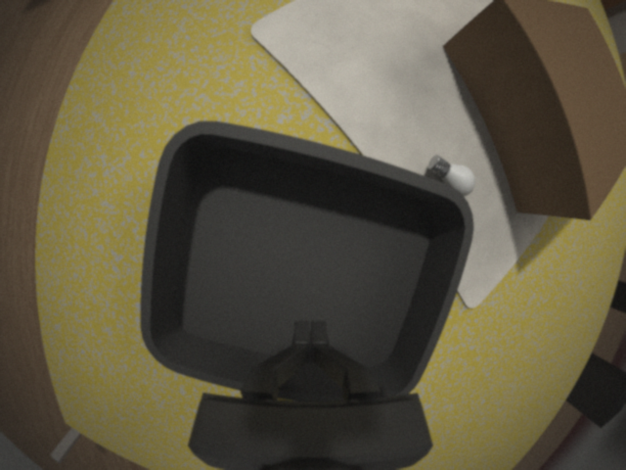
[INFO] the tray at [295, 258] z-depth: 17 centimetres.
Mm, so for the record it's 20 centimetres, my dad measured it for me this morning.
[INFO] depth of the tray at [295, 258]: 20 centimetres.
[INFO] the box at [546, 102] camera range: 12 centimetres.
